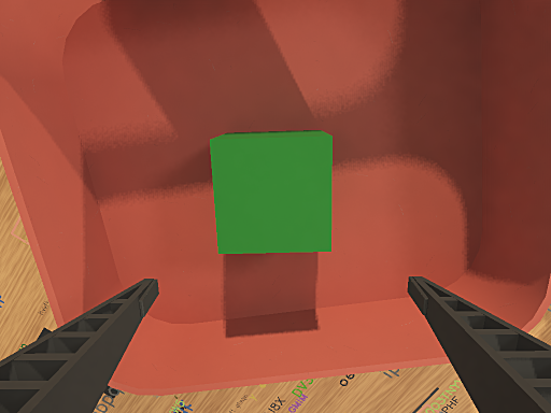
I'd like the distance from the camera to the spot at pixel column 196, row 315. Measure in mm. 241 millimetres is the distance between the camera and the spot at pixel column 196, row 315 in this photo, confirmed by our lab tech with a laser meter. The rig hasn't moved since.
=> Depth: 241 millimetres.
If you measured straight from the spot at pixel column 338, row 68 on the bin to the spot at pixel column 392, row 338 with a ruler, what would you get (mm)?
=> It comes to 151 millimetres.
